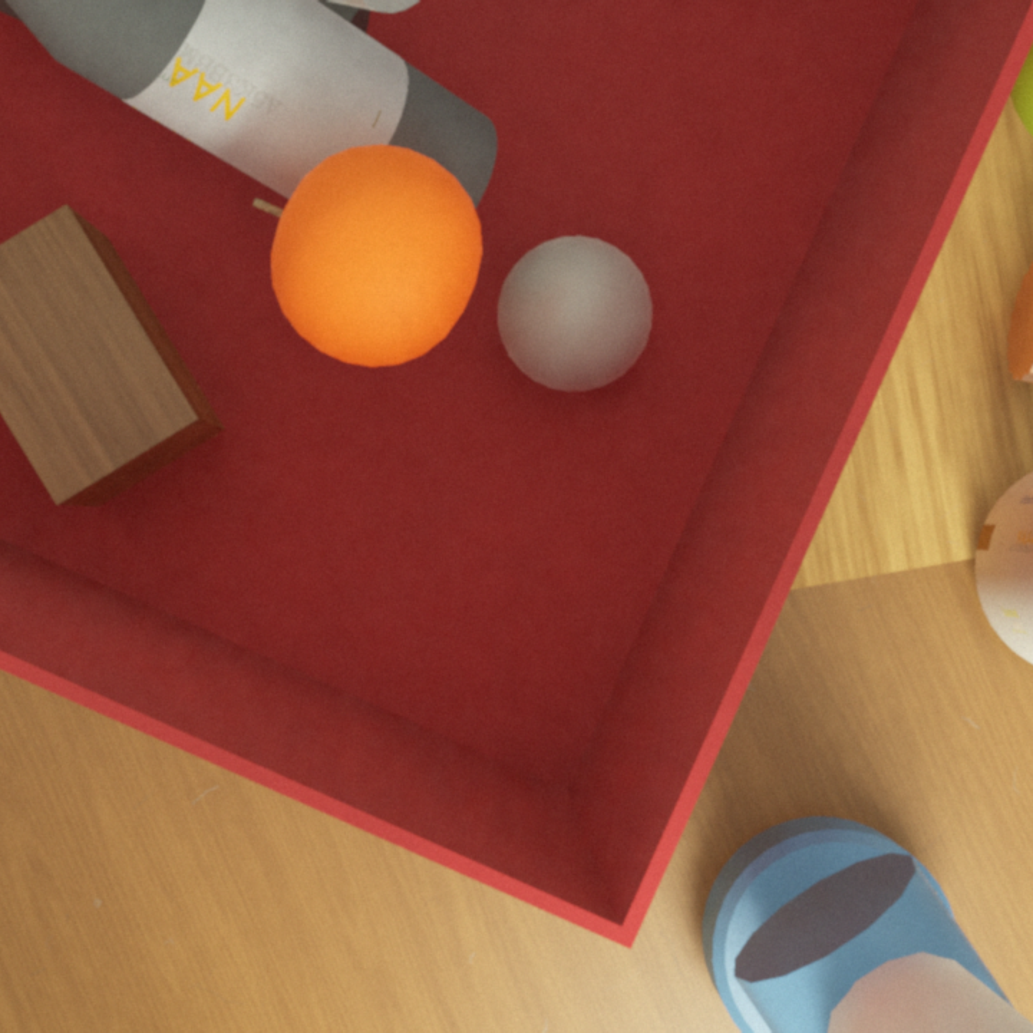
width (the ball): 54 millimetres
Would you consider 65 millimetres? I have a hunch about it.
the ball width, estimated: 54 millimetres
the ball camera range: 590 millimetres
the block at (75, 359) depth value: 578 millimetres
